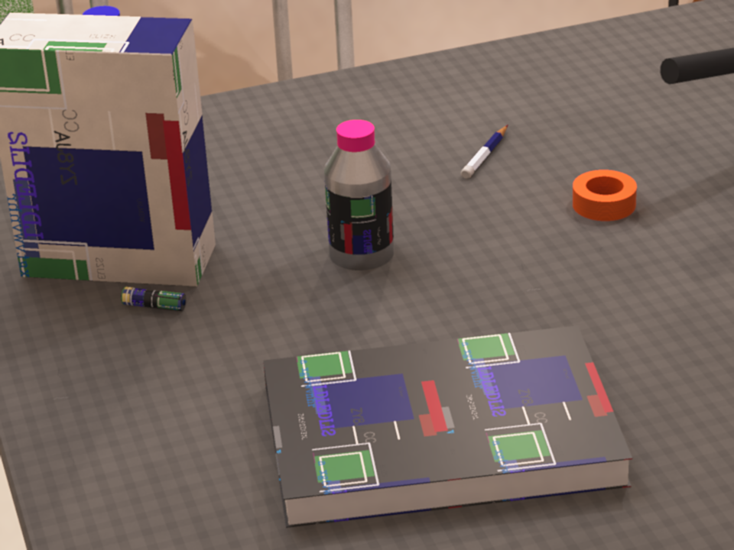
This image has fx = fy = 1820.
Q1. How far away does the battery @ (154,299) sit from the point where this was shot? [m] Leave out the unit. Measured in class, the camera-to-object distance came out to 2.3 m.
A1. 2.3

